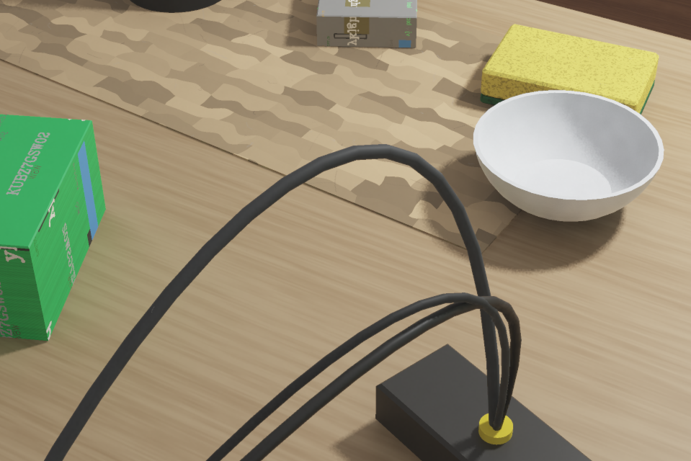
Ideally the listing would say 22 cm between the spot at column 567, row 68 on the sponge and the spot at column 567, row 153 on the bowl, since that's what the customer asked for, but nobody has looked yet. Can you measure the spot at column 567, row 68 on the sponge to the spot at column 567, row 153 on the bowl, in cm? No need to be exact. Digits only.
8
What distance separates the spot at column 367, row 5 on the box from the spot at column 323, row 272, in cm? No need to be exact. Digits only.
28
